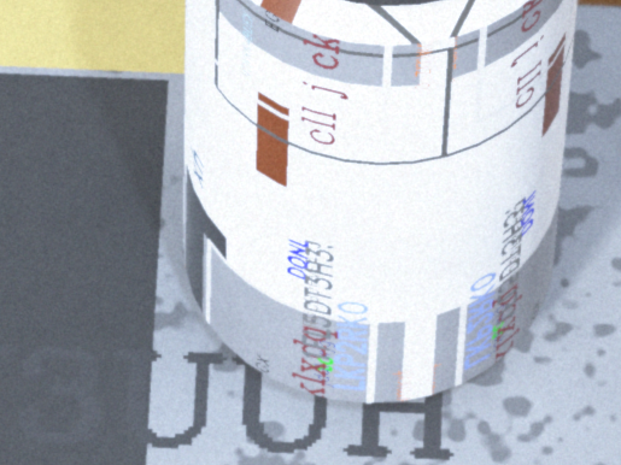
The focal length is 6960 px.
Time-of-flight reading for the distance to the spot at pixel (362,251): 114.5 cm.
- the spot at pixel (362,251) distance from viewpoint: 114.5 cm.
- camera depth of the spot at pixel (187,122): 116 cm.
